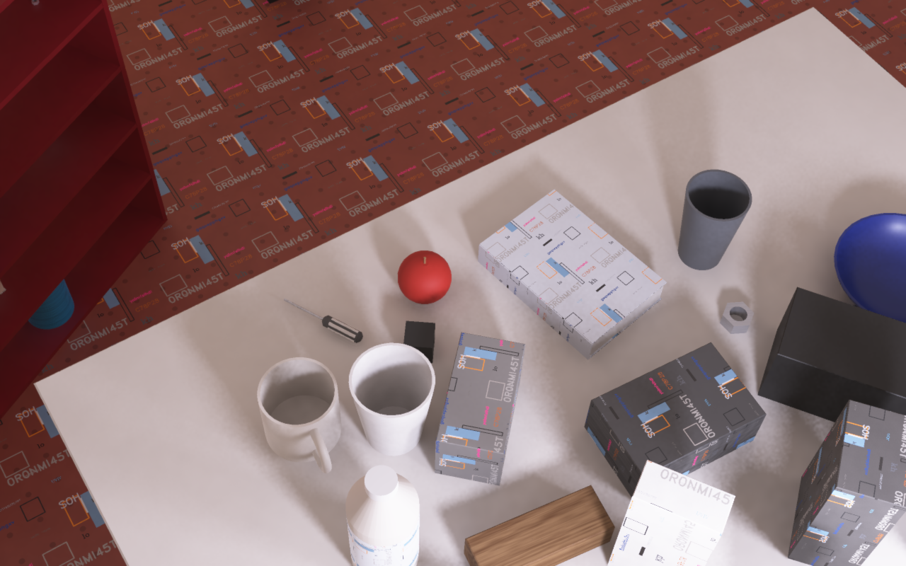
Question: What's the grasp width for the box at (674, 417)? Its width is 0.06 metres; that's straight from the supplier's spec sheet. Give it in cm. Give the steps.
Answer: Physical span = 6.0 cm, as given
Answer: 6.0 cm
